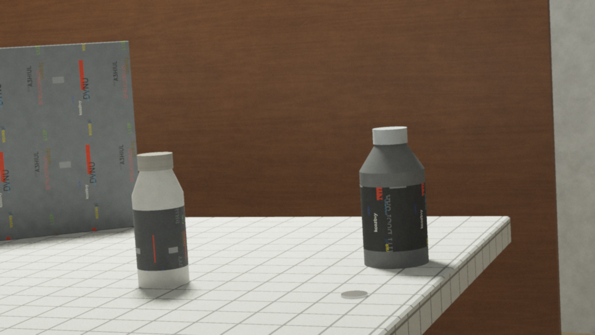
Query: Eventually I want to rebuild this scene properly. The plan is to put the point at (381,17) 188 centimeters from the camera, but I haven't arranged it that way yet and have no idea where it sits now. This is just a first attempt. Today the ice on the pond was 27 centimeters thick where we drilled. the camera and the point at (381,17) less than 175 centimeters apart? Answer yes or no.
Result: yes
